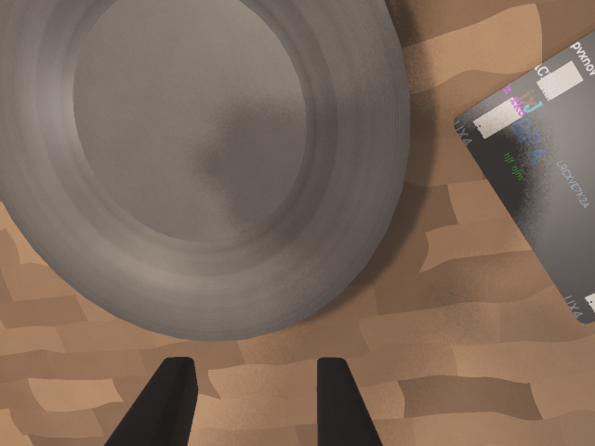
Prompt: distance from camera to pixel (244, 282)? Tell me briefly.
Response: The distance between the lens and pixel (244, 282) is 8.2 inches.

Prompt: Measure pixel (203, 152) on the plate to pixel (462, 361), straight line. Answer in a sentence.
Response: Going straight from pixel (203, 152) on the plate to pixel (462, 361) covers 5 inches.

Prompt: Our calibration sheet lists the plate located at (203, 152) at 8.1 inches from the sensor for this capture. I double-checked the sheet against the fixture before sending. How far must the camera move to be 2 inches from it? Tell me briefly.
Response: That would be 6.1 inches.

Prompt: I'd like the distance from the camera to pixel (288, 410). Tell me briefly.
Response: The depth of pixel (288, 410) is 9.4 inches.

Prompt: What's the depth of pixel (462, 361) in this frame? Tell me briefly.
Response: Pixel (462, 361) sits 8.2 inches from the camera.

